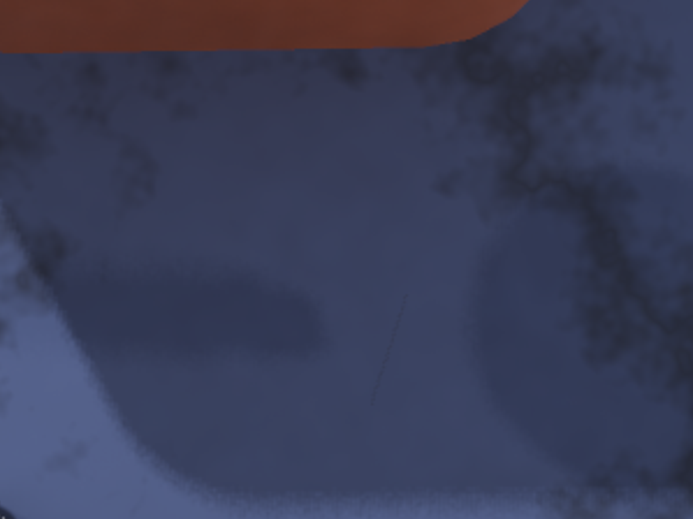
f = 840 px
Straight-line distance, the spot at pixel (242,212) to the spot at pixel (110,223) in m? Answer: 0.03 metres
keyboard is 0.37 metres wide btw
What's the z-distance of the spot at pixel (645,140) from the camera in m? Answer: 0.197 metres
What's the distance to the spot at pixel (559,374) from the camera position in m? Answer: 0.196 metres
